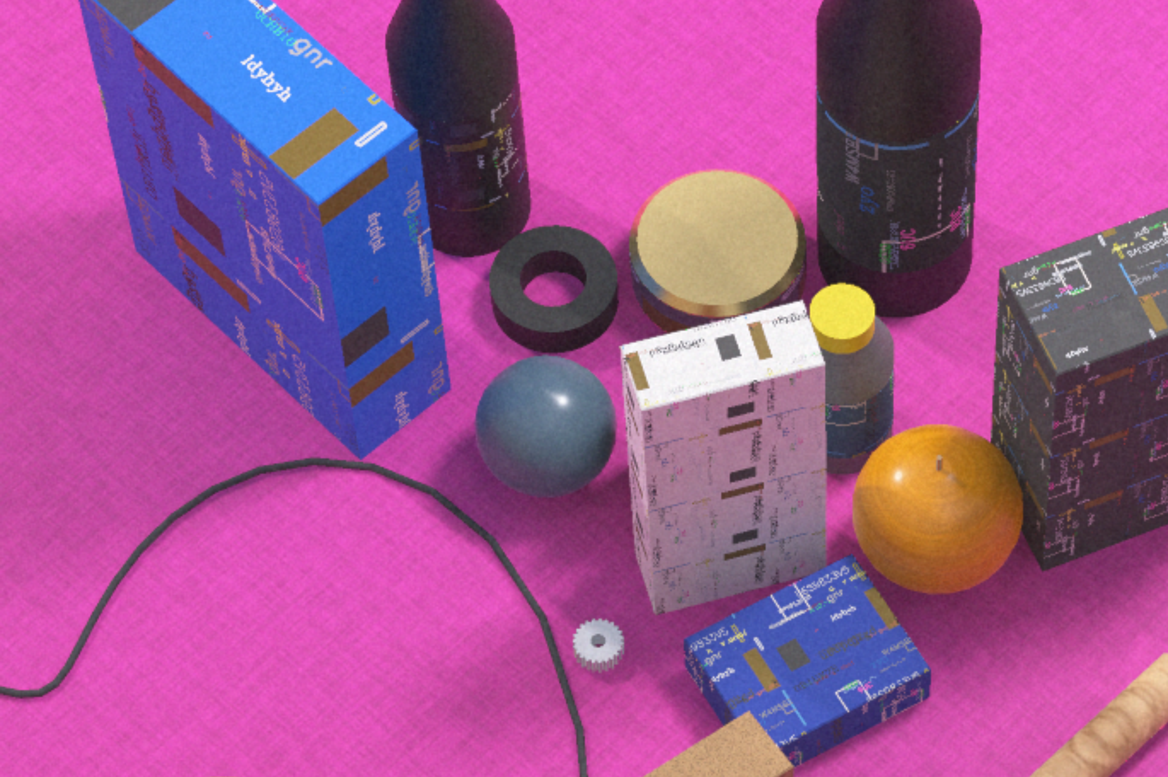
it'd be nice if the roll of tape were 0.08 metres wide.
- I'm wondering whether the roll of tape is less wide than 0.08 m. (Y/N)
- Y
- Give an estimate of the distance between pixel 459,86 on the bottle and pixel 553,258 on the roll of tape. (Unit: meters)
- Around 0.13 m.
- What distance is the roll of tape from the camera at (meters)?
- Looks like 2.38 m.
